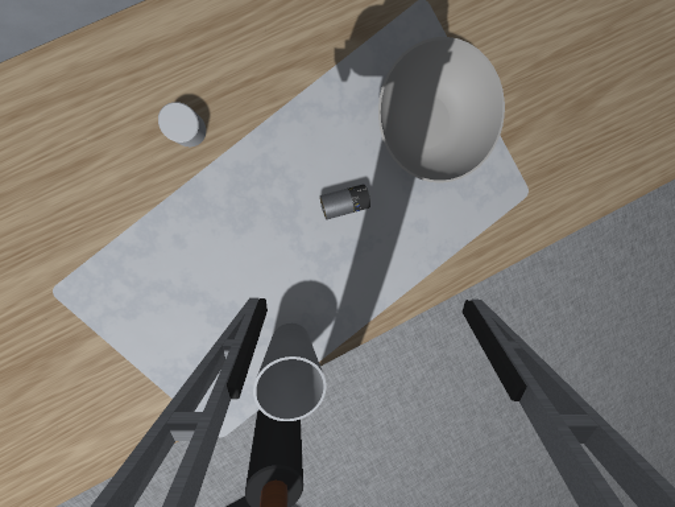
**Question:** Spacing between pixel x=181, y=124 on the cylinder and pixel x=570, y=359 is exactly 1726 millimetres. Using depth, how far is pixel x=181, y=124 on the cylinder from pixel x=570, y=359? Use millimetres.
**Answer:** 1726 mm

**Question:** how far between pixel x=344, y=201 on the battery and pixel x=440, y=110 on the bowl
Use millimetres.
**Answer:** Approximately 187 mm

